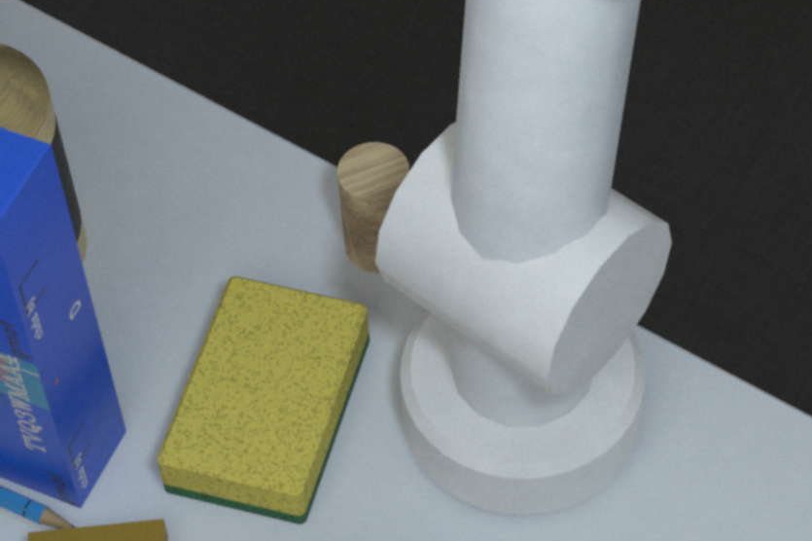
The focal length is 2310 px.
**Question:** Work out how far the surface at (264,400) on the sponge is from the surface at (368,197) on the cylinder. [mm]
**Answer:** 89

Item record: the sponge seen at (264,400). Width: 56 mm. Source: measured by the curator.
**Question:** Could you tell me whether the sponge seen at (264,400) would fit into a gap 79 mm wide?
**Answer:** yes

